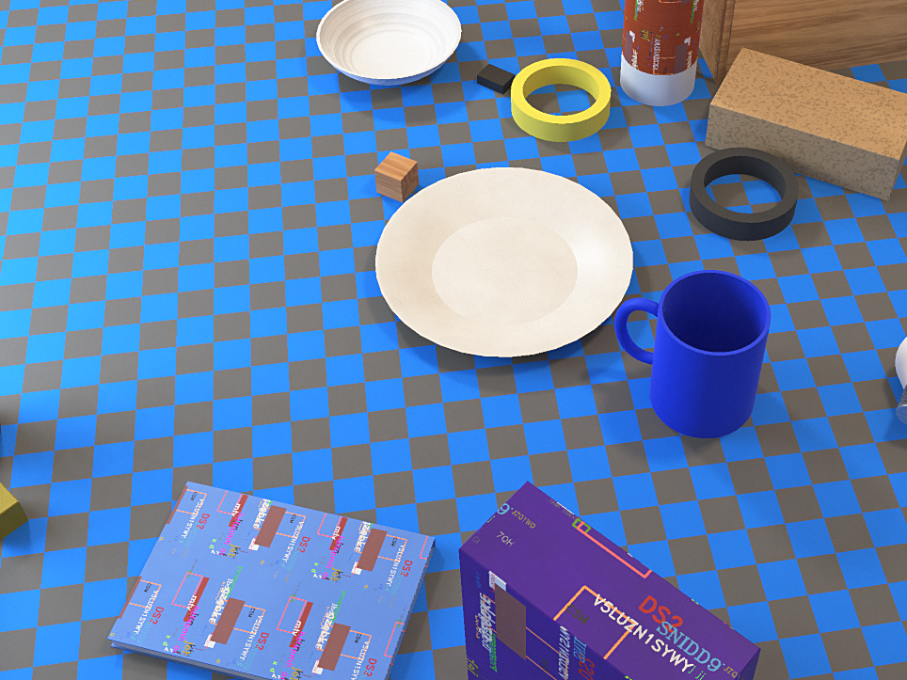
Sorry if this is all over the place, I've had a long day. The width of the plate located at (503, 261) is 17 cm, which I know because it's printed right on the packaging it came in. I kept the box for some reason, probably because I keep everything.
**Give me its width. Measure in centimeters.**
17

